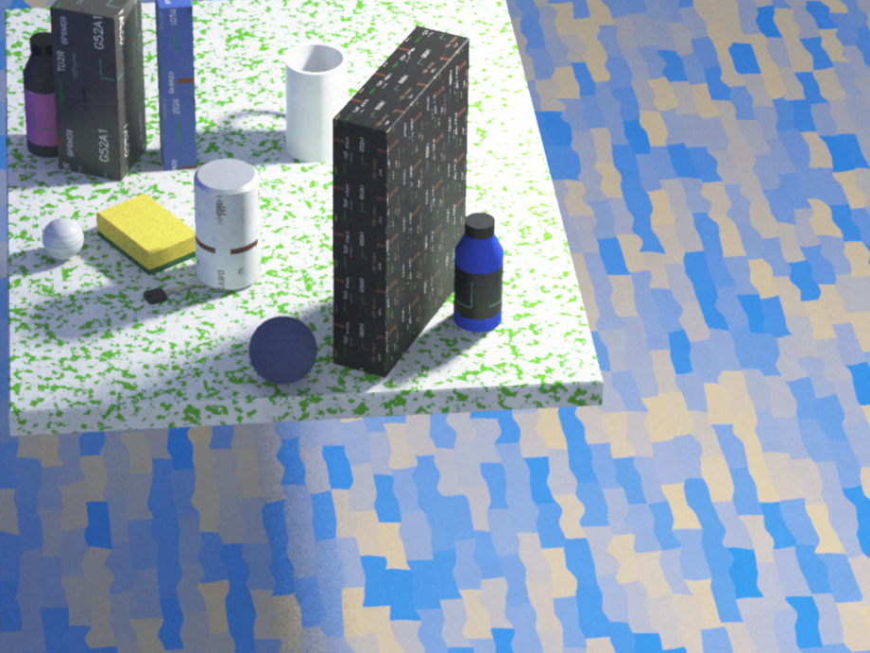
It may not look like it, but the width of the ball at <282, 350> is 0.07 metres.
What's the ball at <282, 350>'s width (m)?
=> 0.07 metres.
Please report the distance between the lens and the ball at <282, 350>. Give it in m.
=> 3.52 metres.
